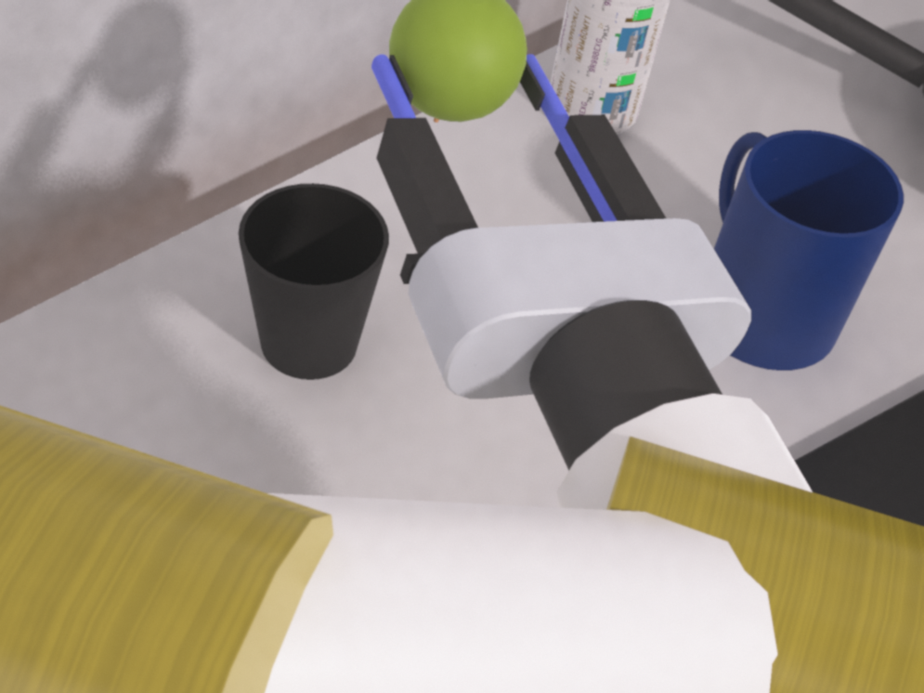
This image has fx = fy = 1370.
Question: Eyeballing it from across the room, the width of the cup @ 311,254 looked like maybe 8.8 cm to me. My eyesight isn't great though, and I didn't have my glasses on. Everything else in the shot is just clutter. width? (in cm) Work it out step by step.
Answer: Depth ~ 75.5 cm
Opposite edges: (242, 259), (372, 299)
Size in the image = sqrt((372 - 242)**2 + (299 - 259)**2) = 136 px
Real size = depth * size in the image / focal length = 75.5 * 136 / 1370 = 7.5 cm
